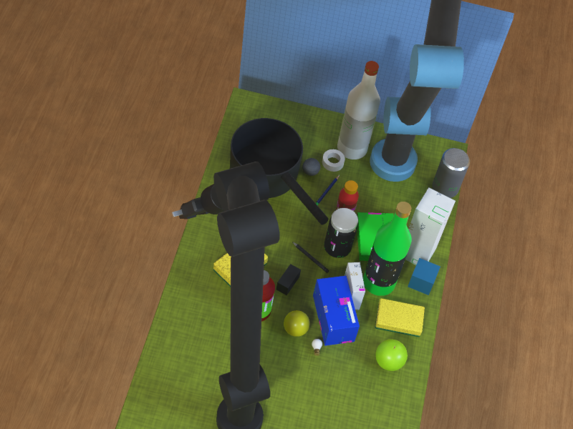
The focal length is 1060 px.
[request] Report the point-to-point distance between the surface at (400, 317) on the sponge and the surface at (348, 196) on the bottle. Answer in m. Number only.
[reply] 0.3
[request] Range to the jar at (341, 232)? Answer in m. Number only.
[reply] 2.36
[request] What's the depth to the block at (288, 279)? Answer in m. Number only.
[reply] 2.36
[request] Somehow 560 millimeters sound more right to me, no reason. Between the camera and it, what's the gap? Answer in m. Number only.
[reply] 2.36
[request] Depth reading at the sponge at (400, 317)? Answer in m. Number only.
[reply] 2.34
